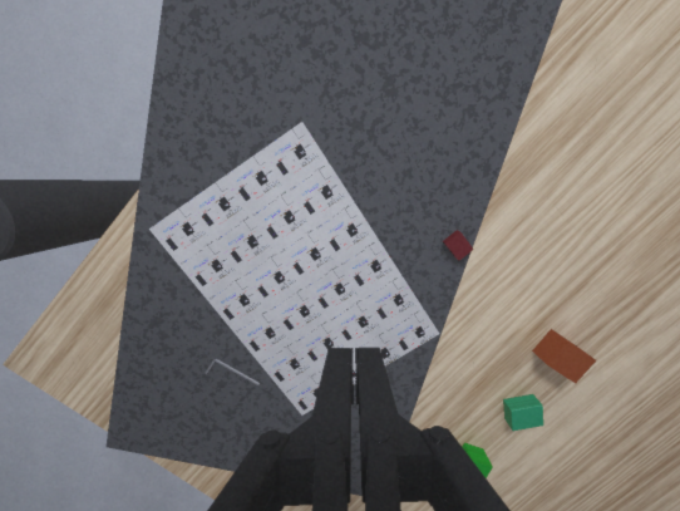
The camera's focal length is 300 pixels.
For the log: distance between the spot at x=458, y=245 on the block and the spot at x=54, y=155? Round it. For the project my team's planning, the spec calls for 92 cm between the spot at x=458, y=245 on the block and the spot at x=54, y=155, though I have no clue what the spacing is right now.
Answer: 118 cm.
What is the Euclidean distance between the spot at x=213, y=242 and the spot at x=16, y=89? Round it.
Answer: 104 cm.
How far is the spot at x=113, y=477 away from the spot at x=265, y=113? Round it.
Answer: 155 cm.
